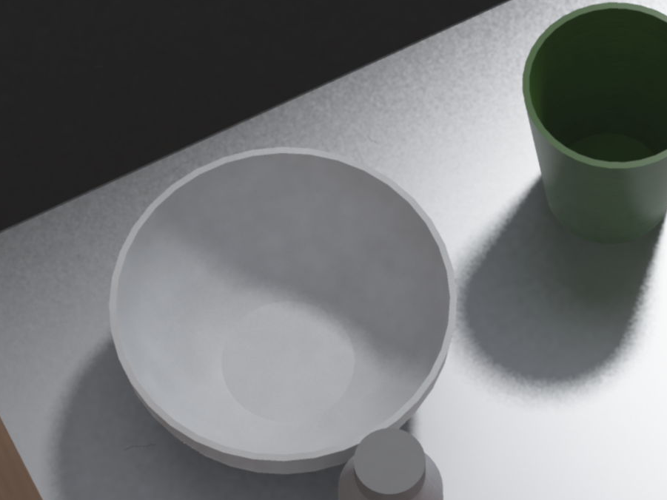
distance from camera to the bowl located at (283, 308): 1.79 m
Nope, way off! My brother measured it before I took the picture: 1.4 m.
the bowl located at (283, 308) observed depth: 1.4 m
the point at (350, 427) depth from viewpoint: 1.37 m
